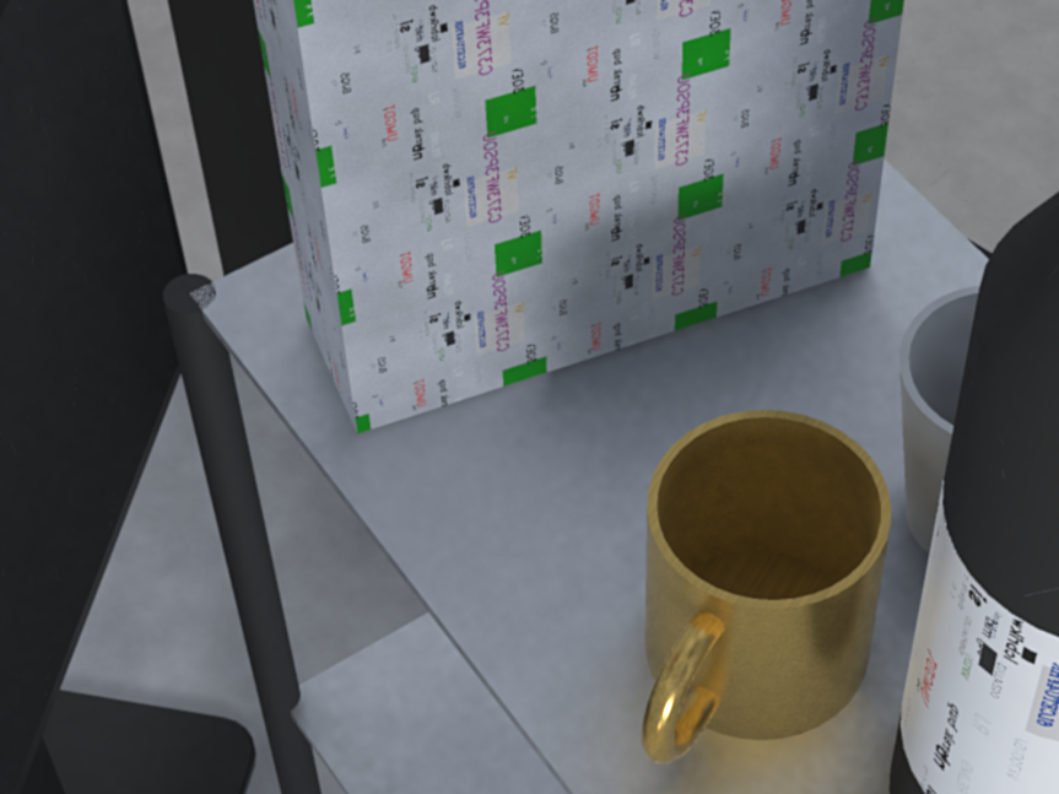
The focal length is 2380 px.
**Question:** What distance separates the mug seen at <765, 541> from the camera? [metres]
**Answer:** Close to 0.795 meters.

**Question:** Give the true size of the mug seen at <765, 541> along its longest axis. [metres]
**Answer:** Estimated 0.105 meters.

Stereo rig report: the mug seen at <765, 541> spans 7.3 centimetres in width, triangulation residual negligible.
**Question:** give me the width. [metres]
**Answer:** From what you told me, 0.073 meters.

